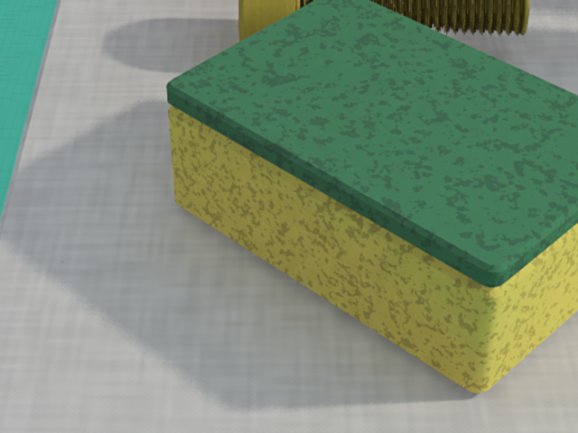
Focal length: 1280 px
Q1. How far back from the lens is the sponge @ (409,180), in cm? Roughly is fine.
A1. 27 centimeters.

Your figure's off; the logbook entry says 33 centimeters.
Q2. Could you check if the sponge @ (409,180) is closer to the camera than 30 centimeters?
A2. No.

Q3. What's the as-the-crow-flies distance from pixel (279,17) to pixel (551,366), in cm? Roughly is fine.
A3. 16 centimeters.

